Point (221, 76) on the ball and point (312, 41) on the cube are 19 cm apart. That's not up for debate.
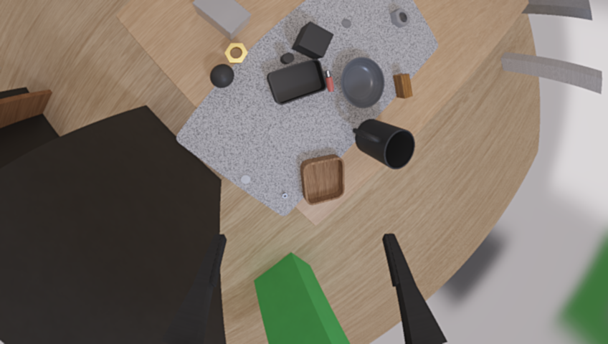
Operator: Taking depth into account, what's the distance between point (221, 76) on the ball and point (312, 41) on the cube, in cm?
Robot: 19 centimeters
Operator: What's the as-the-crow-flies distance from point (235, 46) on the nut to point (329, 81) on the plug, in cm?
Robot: approximately 21.9 centimeters
